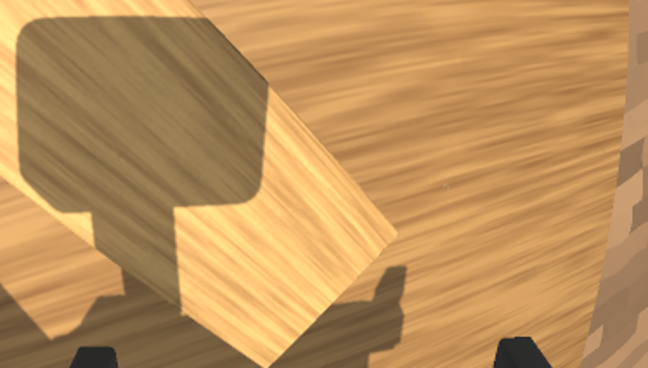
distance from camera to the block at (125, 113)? 0.093 m
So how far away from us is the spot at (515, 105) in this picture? 0.201 m
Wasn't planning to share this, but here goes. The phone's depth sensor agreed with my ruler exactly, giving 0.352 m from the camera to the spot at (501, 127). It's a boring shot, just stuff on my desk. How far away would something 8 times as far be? 2.816 m
